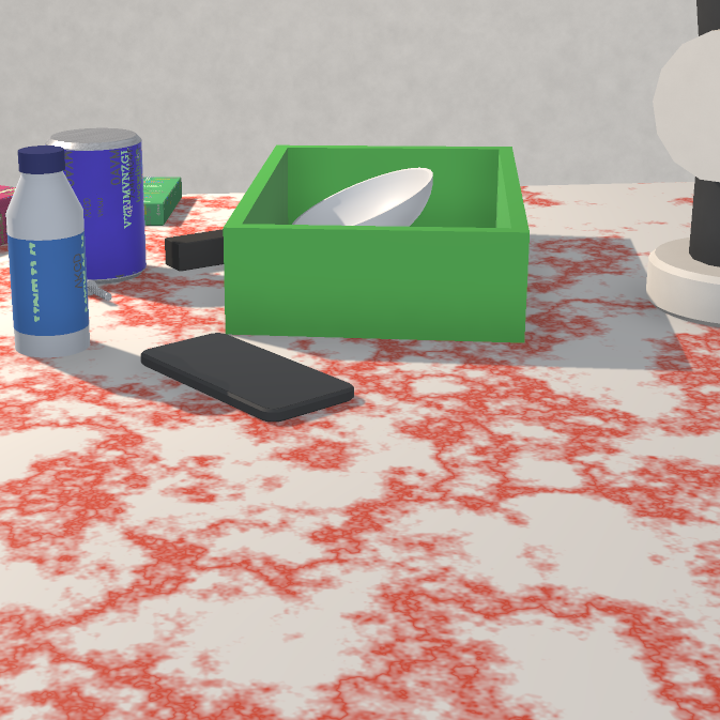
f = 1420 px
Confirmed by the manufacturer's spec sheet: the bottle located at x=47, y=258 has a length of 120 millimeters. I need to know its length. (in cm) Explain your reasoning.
True size ≈ 12.0 cm (your figure)
Answer: 12.0 cm
